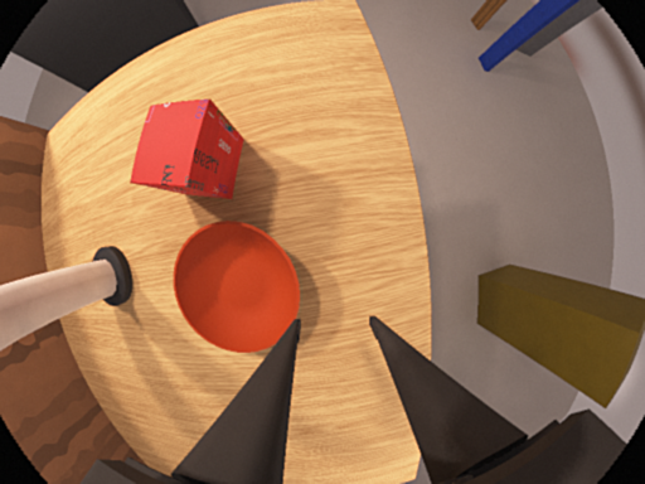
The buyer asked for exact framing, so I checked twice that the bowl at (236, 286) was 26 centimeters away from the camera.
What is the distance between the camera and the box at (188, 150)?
15 centimeters.

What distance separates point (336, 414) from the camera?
28.5 centimeters.

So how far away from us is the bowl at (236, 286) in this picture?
26 centimeters.

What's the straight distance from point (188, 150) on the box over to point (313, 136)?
15.1 centimeters.

